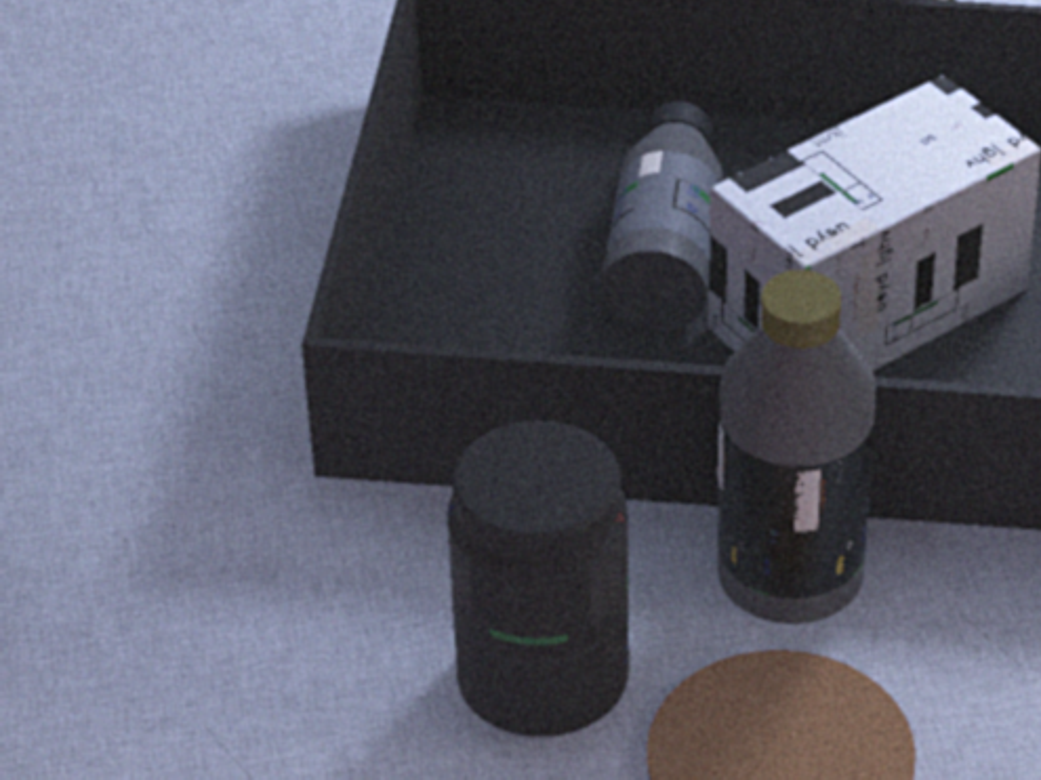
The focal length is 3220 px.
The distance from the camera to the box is 133.9 centimetres.
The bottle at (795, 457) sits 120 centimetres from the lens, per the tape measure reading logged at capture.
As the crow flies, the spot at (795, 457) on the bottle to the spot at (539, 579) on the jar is 11.3 centimetres.
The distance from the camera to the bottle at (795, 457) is 120 centimetres.
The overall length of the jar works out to 12.2 centimetres.
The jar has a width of 6.5 centimetres.
